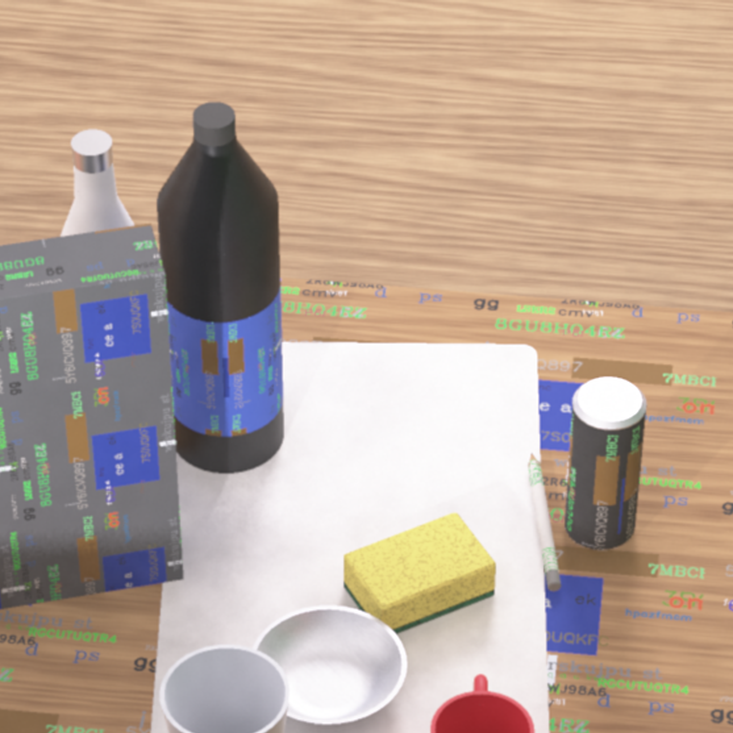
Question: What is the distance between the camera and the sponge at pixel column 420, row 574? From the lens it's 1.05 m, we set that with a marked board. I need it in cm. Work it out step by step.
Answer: Depth = 105.0 cm, as given
No estimate is needed, so the answer is 105.0 cm.
